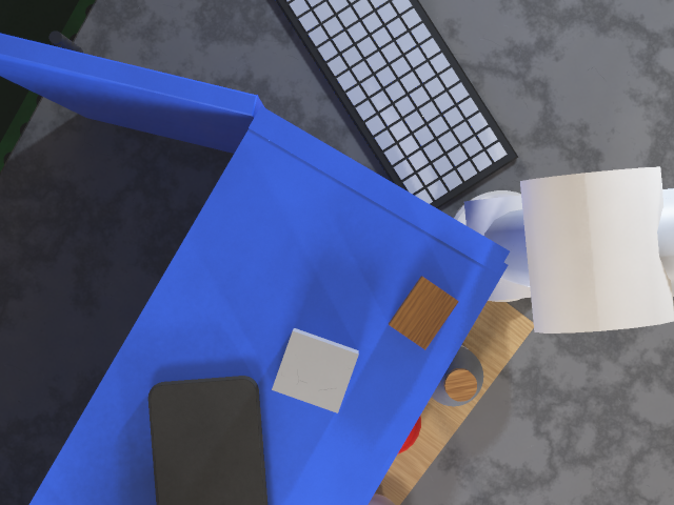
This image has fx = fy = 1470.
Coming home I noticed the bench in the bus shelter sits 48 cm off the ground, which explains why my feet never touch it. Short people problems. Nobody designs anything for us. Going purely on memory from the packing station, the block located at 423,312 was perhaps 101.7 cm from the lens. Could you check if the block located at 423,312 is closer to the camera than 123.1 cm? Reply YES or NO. YES
